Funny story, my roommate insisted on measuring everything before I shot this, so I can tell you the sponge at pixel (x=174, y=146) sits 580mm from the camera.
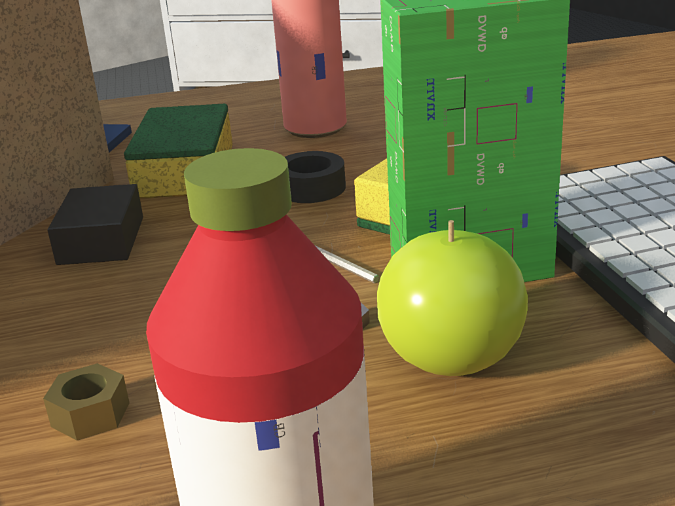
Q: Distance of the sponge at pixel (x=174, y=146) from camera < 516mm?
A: no
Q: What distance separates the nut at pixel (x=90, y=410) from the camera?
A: 372mm
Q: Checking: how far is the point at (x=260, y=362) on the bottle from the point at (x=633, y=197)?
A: 343mm
